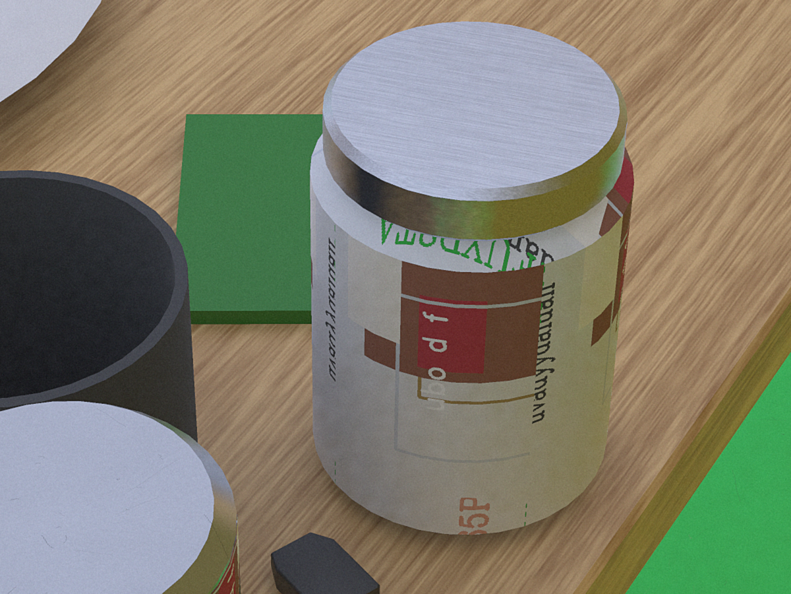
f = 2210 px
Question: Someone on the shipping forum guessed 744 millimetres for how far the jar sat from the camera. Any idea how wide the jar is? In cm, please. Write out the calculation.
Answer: Distance ≈ 53.7 cm
Endpoints: (311, 278), (623, 278)
Apparent size = 623 − 311 = 312 px
Physical size = distance × apparent size ÷ focal length = 53.7 × 312 ÷ 2210 = 7.6 cm
